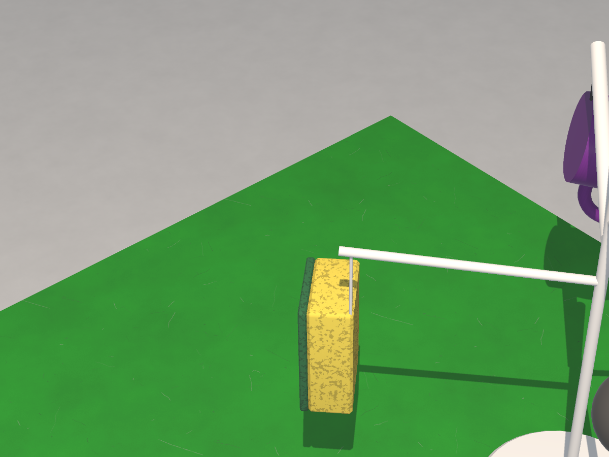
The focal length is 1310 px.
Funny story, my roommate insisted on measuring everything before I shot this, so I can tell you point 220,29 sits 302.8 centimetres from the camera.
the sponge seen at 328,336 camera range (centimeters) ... 88.9
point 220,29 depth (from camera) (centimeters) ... 302.8
